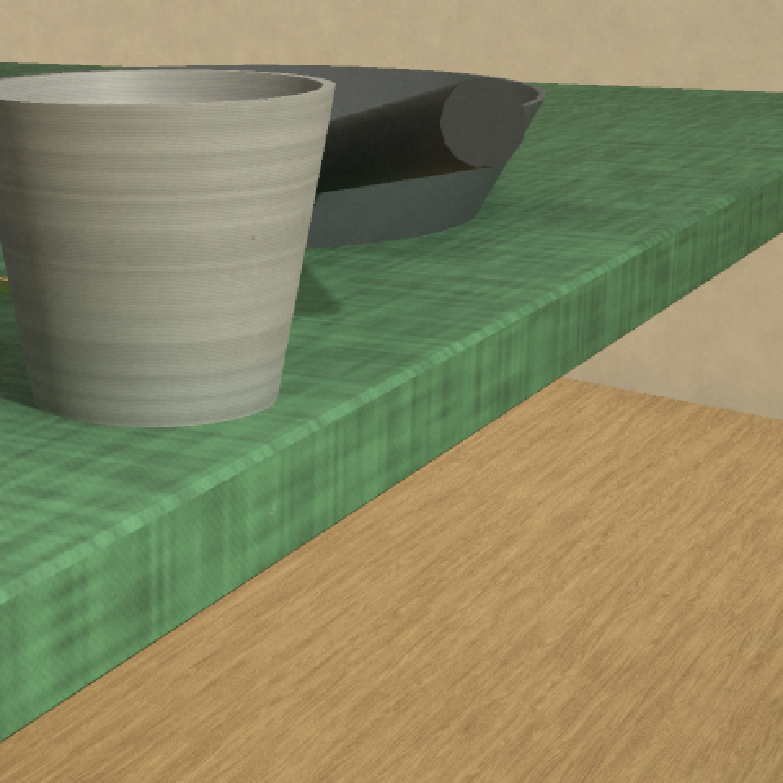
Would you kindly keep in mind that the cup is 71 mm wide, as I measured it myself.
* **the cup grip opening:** 71 mm
